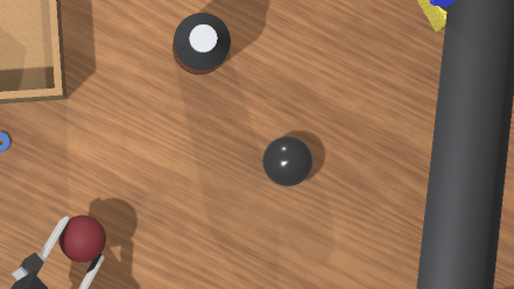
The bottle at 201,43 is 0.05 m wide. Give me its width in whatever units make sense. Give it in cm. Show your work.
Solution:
True span = 5.0 cm (as stated)
There's nothing to calculate: the width is 5.0 cm.
